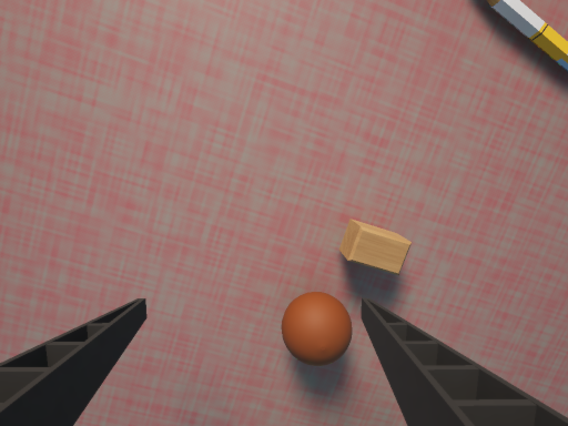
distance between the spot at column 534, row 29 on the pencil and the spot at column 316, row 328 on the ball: 196 millimetres
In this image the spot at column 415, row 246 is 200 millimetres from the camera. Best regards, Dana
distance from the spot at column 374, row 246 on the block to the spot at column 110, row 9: 179 millimetres
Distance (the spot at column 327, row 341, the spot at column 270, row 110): 124 millimetres
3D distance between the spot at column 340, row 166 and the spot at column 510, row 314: 149 millimetres
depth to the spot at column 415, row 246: 200 millimetres
